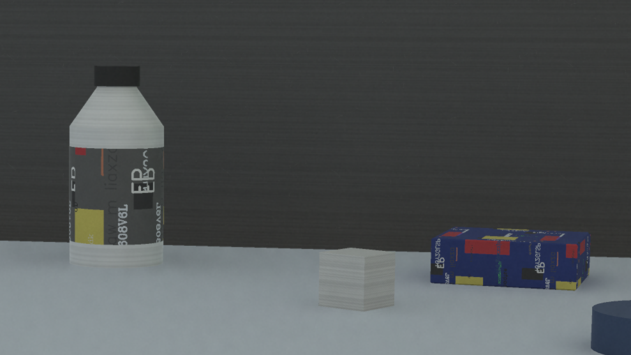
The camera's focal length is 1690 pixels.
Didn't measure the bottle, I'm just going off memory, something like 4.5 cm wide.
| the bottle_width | 6.1 cm |
